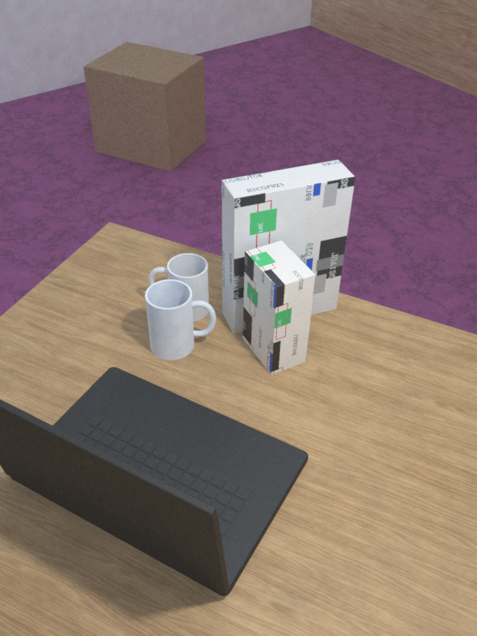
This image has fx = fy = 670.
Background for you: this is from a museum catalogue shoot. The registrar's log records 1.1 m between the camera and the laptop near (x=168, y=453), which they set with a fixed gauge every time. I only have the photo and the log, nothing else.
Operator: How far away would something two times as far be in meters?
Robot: 2.2
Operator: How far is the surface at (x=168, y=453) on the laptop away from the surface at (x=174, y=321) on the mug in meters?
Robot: 0.244
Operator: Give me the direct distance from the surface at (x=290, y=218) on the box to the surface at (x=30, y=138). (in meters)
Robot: 3.426
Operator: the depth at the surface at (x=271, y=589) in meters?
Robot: 0.944
